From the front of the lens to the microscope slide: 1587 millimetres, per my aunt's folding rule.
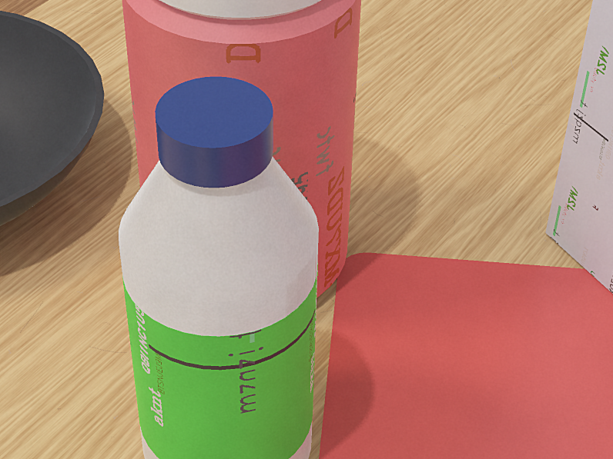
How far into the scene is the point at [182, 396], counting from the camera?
351 millimetres
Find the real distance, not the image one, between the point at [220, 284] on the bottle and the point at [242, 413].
51 millimetres
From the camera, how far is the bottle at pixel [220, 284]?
321 millimetres
